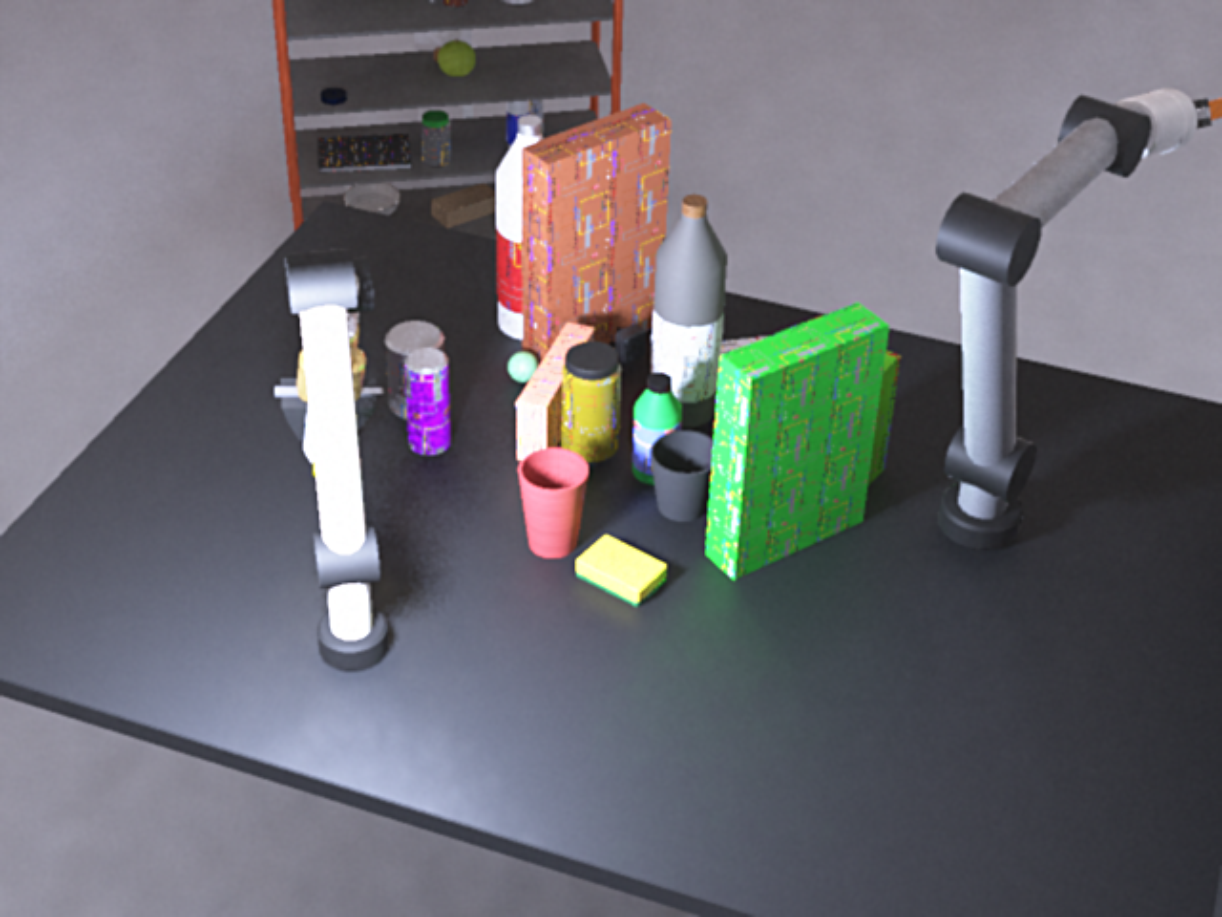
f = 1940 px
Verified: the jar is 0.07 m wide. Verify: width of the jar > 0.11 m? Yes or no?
No
